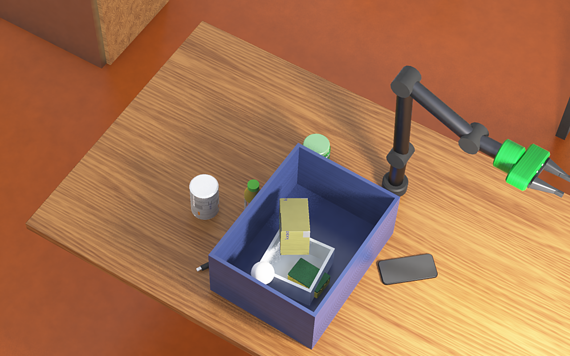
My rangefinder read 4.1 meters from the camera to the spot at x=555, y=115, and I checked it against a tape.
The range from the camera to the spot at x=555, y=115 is 4.1 meters.
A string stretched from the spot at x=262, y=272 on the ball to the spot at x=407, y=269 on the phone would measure 0.4 meters.
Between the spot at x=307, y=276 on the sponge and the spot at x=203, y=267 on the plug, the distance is 0.3 meters.
